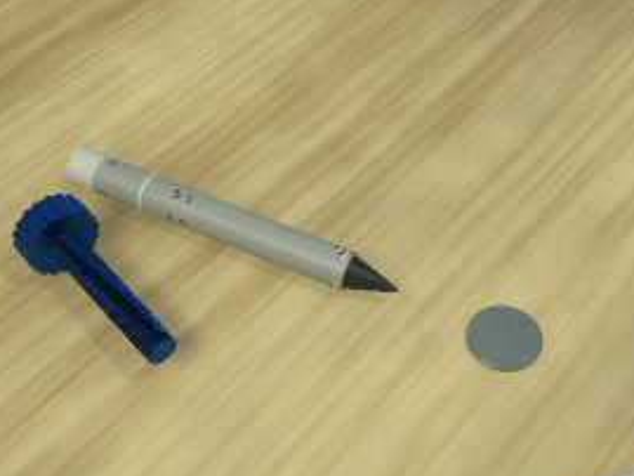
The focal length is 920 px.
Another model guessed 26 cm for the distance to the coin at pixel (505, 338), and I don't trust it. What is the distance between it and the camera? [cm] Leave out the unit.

26.9

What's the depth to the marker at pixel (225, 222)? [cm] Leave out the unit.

28.3

